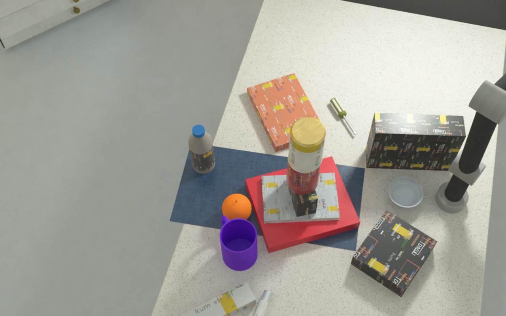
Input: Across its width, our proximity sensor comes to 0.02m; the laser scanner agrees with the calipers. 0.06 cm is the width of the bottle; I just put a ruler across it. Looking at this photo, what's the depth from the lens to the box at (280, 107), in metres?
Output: 1.77m
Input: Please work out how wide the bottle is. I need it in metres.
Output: That 0.06 cm doesn't fit this picture. I'd estimate 0.06m.
